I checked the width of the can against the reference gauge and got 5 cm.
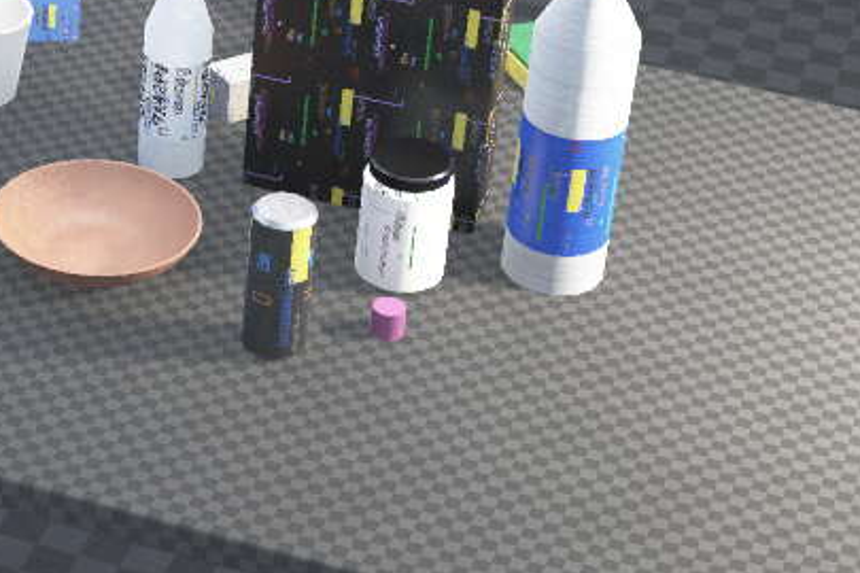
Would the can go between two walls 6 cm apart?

yes

